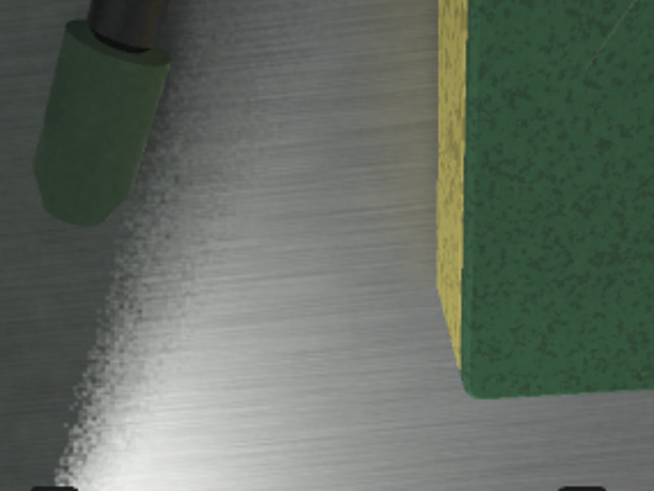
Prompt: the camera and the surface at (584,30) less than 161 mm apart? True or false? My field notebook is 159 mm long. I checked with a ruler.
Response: true

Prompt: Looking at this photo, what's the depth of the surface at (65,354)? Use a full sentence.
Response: The distance from the camera to the surface at (65,354) is 199 mm.

